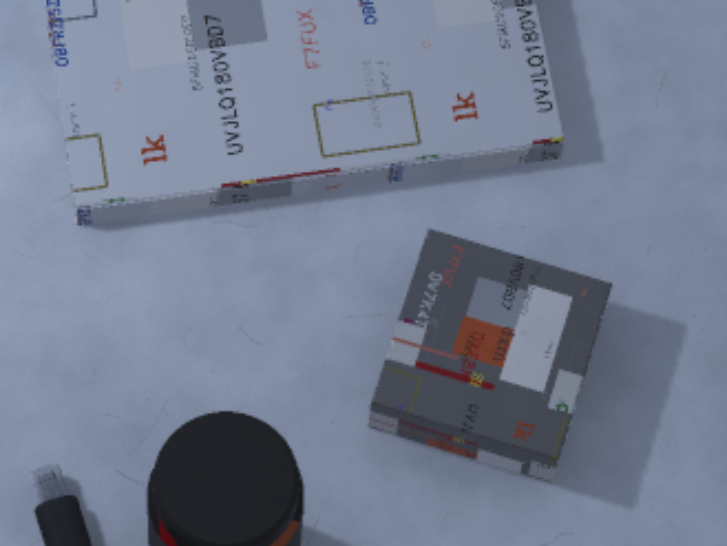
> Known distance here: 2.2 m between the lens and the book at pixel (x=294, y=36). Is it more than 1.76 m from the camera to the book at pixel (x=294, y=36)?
yes
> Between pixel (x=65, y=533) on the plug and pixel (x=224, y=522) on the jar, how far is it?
0.16 m
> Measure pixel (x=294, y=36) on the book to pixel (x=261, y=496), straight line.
0.35 m
